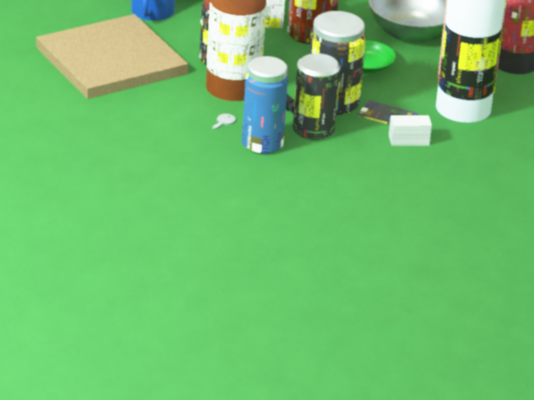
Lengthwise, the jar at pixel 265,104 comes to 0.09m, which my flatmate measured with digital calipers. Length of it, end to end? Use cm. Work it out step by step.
True size = 9.0 cm (from the question)
No estimate is needed, so the answer is 9.0 cm.
